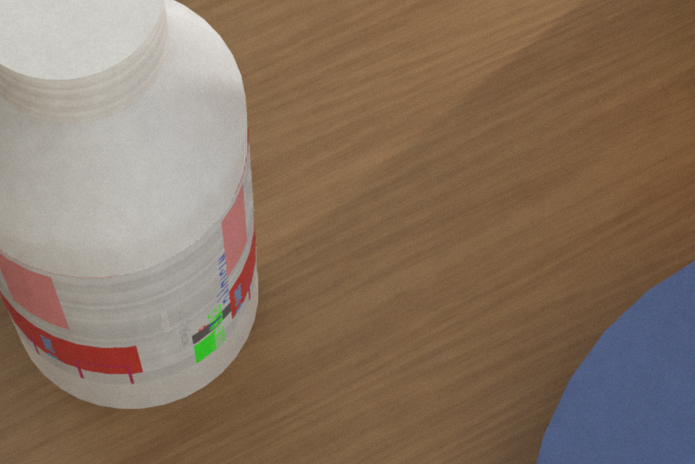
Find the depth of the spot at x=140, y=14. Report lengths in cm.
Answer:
24
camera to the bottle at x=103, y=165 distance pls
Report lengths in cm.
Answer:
25
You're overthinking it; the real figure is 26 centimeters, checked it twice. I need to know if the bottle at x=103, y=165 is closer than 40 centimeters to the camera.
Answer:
yes
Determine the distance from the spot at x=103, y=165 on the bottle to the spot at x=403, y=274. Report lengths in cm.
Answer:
11
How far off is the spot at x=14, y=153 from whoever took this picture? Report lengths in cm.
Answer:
26
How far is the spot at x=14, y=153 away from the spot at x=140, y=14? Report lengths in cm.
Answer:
3
